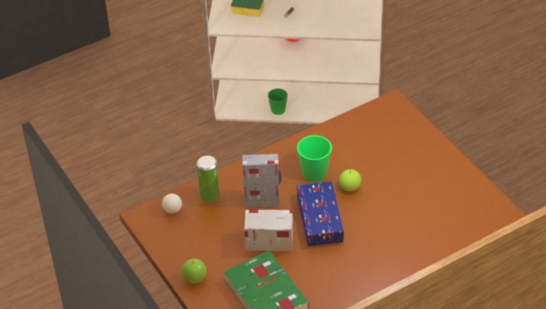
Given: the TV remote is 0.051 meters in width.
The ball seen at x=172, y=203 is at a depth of 3.43 meters.
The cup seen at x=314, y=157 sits 3.56 meters from the camera.
